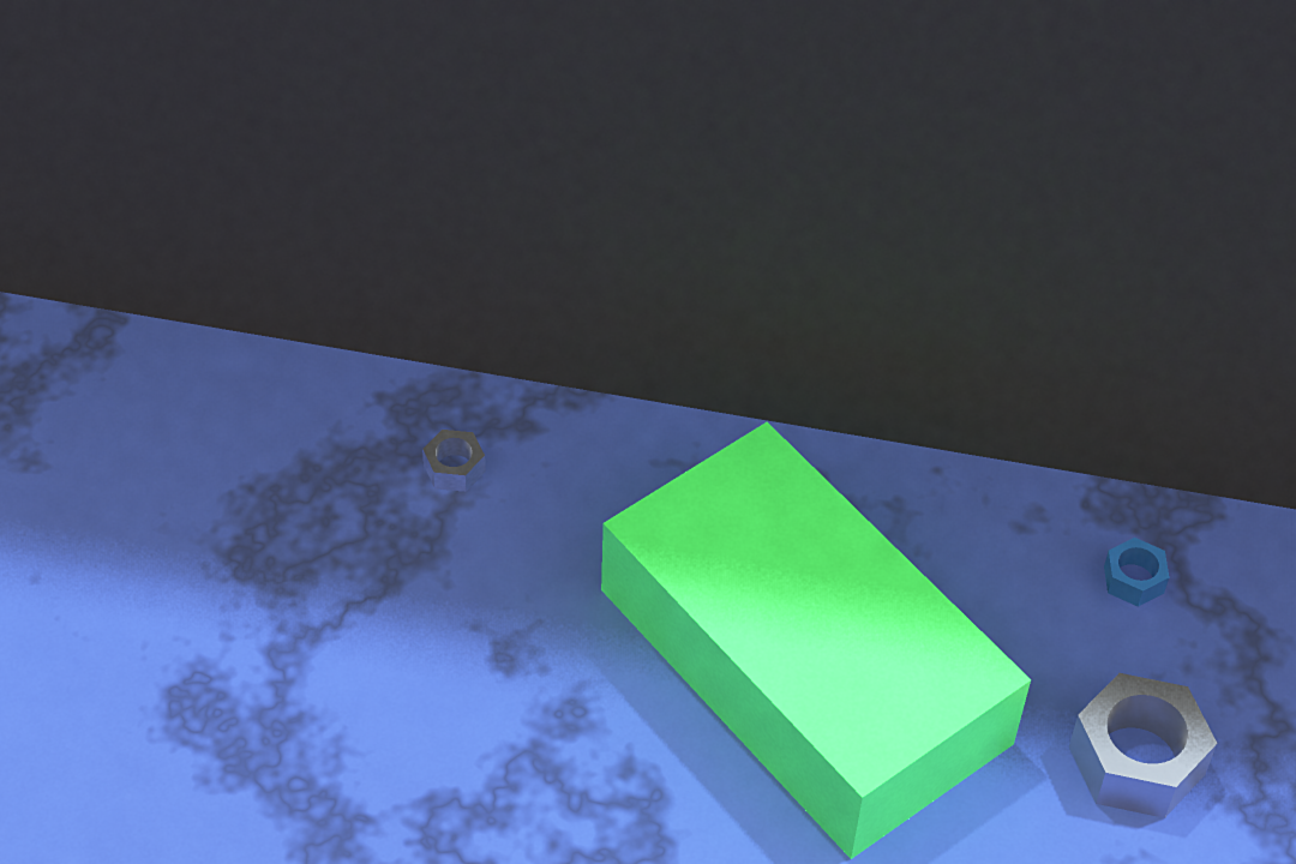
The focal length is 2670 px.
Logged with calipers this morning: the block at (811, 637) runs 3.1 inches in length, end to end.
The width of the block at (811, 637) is 1.8 inches.
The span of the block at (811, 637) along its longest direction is 3.1 inches.
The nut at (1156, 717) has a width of 1 inch.
